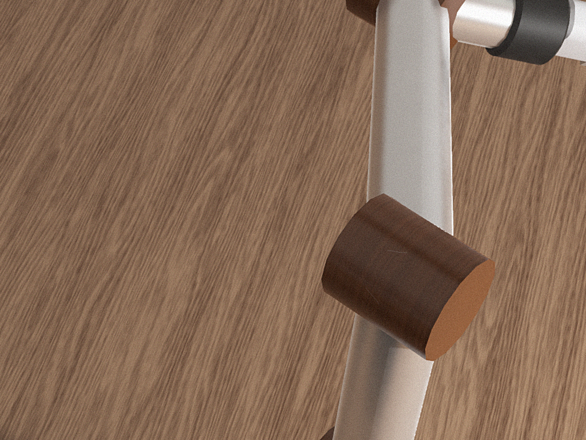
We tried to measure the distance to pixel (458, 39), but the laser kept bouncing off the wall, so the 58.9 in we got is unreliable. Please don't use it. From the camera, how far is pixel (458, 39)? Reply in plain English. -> About 42.2 in from the camera.
